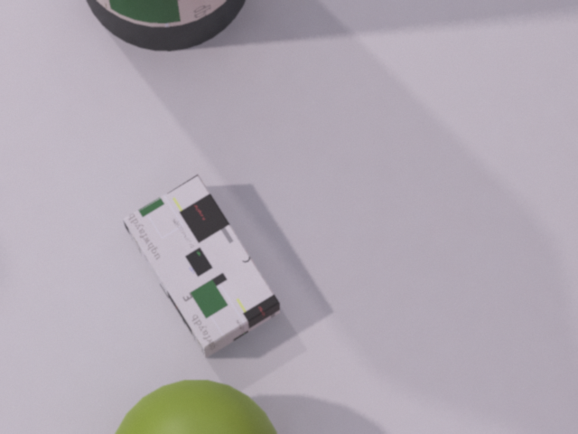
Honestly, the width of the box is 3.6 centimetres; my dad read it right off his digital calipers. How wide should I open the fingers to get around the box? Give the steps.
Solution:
Physical span ≈ 3.6 cm, as given
There's nothing to calculate: the width is 3.6 cm.
